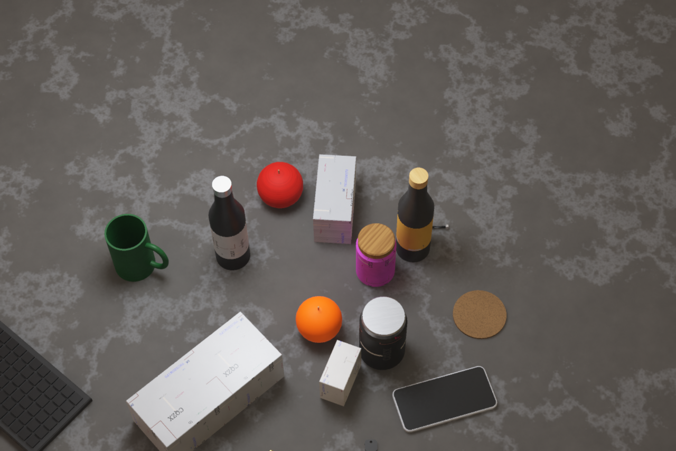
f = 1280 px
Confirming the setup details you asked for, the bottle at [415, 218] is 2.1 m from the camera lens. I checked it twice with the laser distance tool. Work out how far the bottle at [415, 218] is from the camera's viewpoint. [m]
2.1 m
